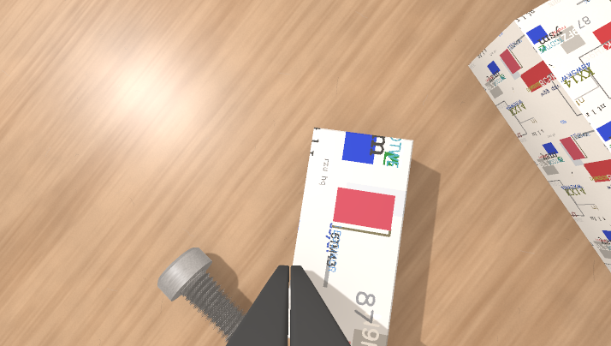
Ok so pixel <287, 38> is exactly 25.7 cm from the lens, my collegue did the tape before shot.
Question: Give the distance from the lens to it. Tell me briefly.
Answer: 25.7 cm.

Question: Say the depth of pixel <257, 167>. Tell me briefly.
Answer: Depth: 24.7 cm.

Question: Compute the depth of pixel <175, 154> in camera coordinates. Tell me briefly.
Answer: That's 25.1 cm.

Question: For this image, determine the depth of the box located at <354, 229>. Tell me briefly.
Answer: Depth: 19.9 cm.

